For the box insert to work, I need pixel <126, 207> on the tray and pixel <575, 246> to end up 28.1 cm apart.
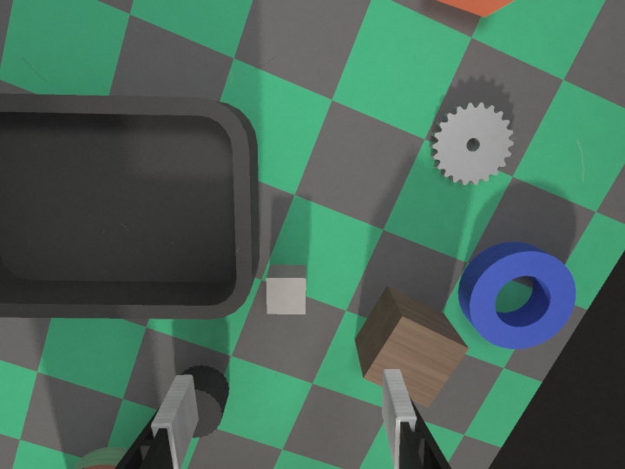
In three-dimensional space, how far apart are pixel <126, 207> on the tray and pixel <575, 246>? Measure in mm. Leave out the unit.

266

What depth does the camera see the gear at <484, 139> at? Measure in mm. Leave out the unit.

224

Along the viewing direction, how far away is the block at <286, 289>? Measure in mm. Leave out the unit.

230

